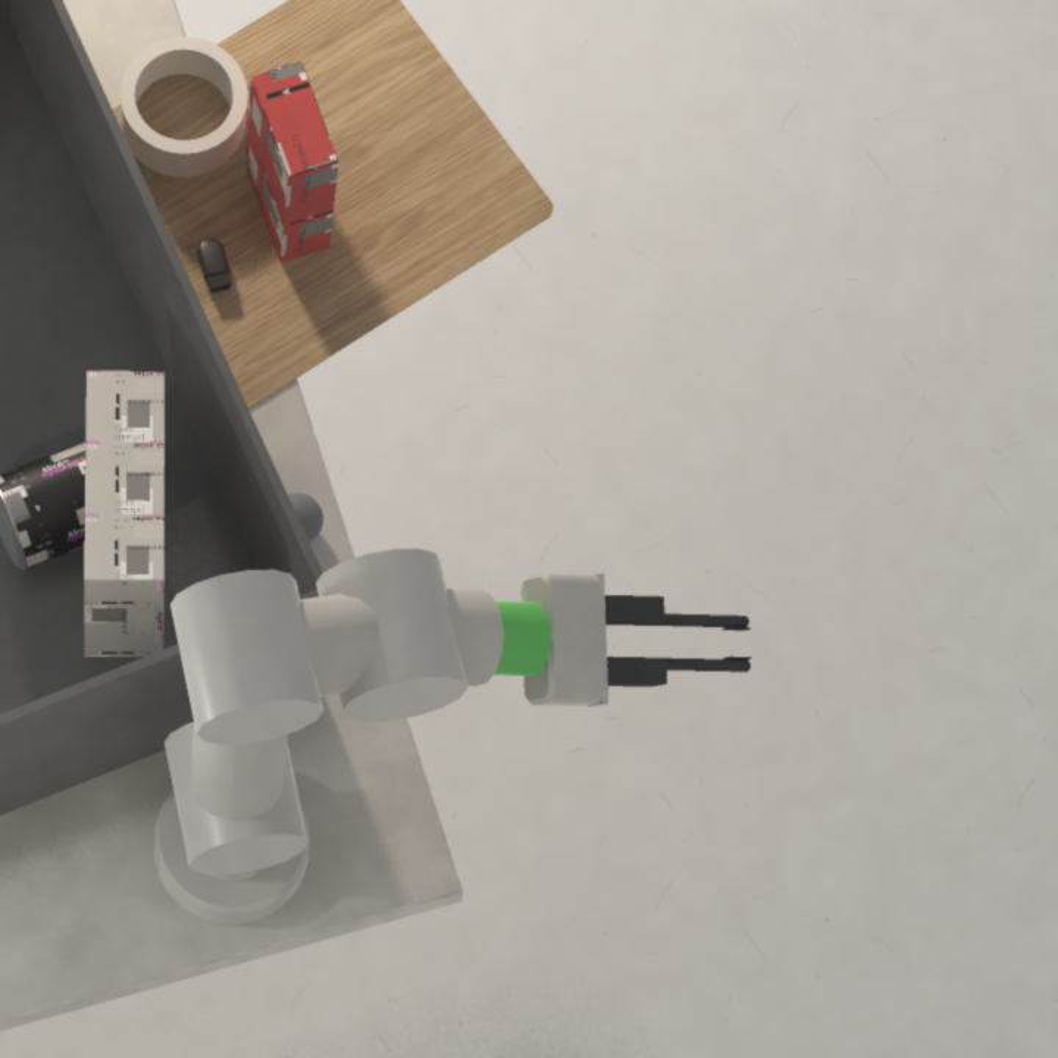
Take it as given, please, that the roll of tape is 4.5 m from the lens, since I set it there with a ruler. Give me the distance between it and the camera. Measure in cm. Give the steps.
Distance: about 450.0 cm (given)
No estimate is needed, so the answer is 450.0 cm.
